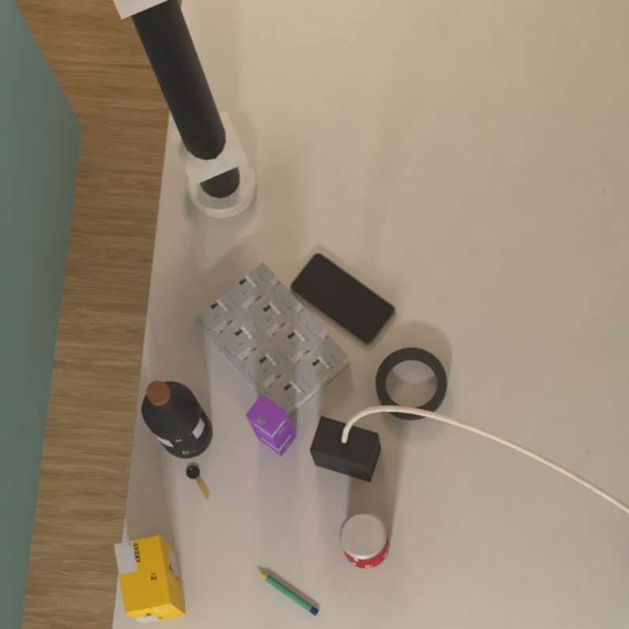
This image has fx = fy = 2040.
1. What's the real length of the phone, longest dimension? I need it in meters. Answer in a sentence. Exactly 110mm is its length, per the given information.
That's given as 0.11m.
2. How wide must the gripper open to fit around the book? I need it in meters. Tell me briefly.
0.1m wide.
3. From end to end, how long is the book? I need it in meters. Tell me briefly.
0.15m end to end.
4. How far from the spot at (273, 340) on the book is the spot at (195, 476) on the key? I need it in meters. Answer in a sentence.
It comes to 0.17m.
